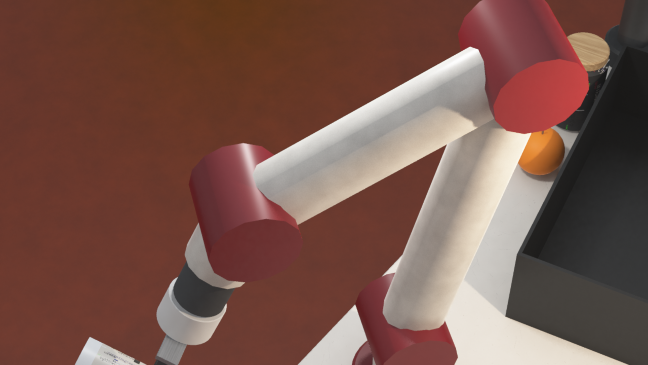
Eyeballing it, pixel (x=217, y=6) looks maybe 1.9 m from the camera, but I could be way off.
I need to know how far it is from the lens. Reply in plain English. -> The range from the camera to pixel (x=217, y=6) is 3.01 m.
